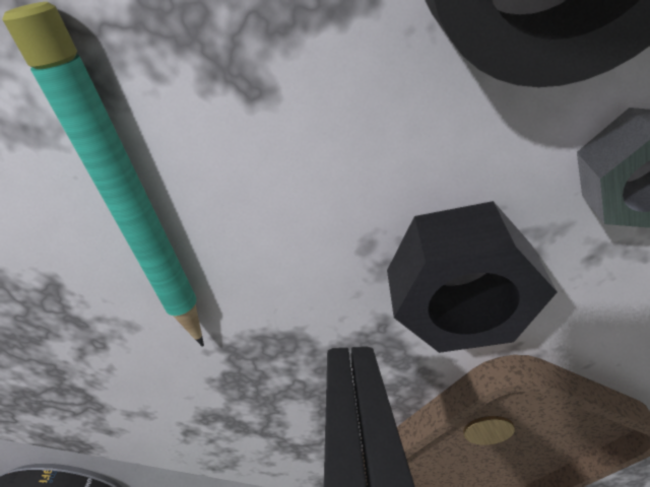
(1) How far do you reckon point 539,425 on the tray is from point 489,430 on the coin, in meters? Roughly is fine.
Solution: 0.02
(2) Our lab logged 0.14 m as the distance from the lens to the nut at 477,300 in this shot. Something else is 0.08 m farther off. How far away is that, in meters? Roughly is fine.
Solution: 0.22
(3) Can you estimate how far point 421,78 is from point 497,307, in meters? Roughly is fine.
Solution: 0.07
